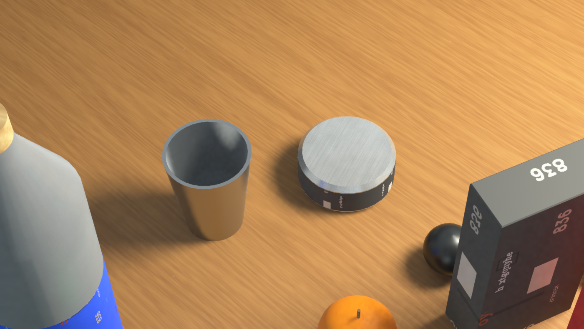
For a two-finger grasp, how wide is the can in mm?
~83 millimeters
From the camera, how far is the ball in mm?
~862 millimeters
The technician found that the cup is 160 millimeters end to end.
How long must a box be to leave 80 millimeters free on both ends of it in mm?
320 millimeters
